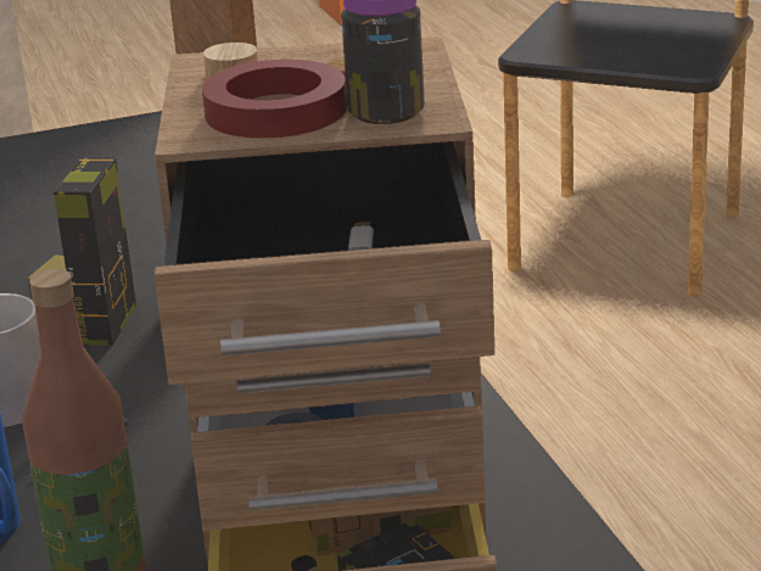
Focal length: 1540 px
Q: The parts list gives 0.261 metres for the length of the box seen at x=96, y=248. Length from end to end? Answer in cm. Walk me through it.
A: True span = 26.1 cm (from the question)
So the length is 26.1 cm.
